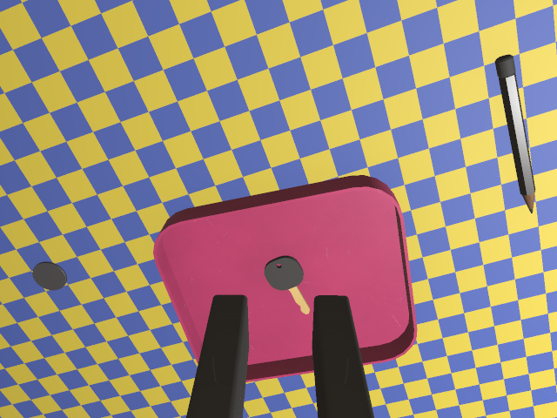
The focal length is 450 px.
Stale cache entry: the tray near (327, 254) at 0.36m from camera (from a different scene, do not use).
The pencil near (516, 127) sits 0.27m from the camera.
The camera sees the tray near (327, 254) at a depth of 0.33m.
